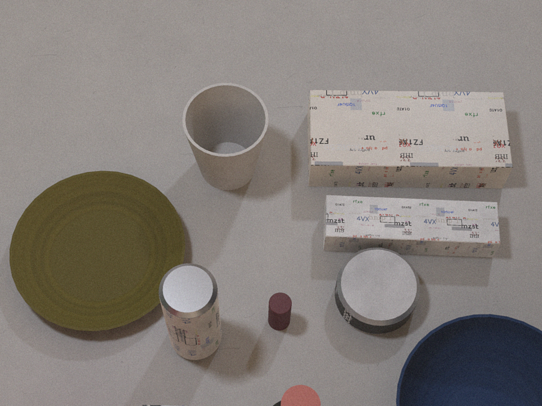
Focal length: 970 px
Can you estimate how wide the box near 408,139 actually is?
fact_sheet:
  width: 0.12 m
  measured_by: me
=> 0.12 m
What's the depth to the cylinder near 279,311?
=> 1.082 m
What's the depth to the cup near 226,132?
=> 1.221 m
